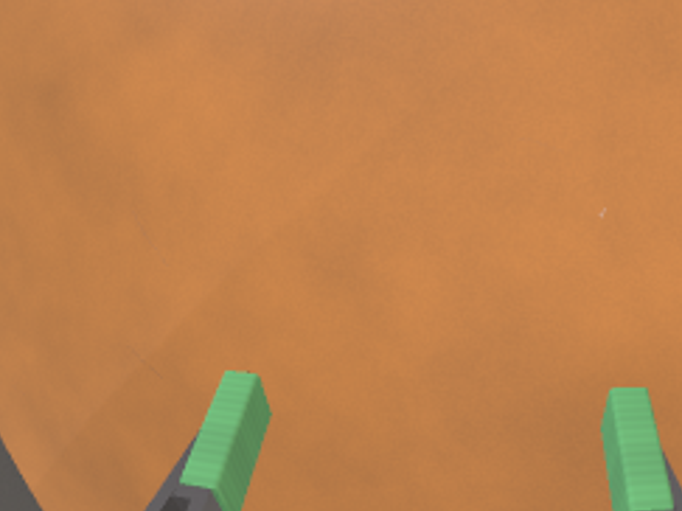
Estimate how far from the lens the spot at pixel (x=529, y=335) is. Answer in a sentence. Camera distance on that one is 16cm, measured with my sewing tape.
The depth of the spot at pixel (x=529, y=335) is 16cm.

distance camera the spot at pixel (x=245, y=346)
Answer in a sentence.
Seen from the camera, the spot at pixel (x=245, y=346) lies at a depth of 19.9cm.

